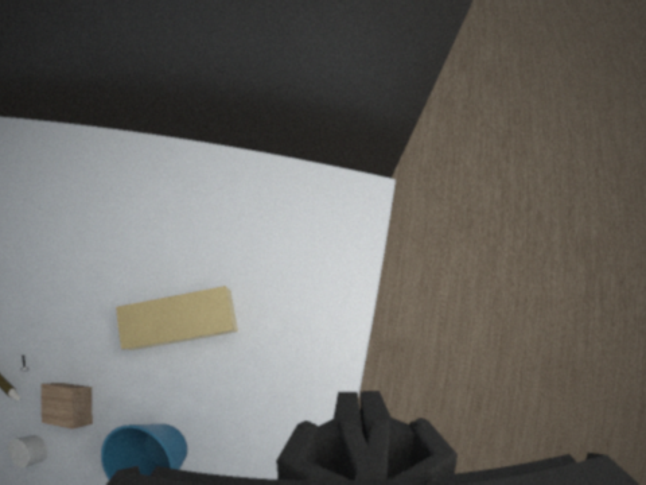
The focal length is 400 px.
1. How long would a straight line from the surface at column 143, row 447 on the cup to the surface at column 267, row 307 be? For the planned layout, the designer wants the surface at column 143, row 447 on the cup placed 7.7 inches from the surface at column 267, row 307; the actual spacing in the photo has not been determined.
~8.8 inches
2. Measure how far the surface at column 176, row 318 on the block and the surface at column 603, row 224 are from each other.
~68.9 inches
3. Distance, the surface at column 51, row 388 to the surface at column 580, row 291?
~65.9 inches
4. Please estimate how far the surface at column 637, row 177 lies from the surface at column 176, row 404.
~84.2 inches
